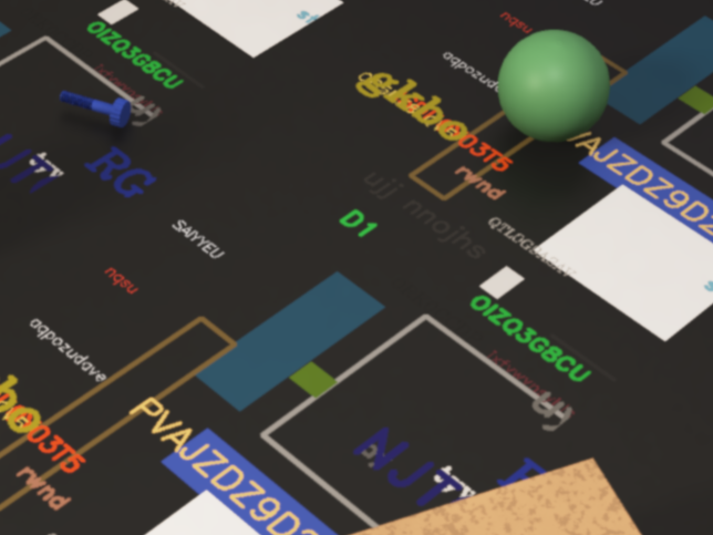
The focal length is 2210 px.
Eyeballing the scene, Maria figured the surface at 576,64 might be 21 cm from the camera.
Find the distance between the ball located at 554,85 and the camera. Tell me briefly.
The camera sees the ball located at 554,85 at a depth of 109.7 cm.
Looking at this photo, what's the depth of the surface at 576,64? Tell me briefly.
The depth of the surface at 576,64 is 109.9 cm.
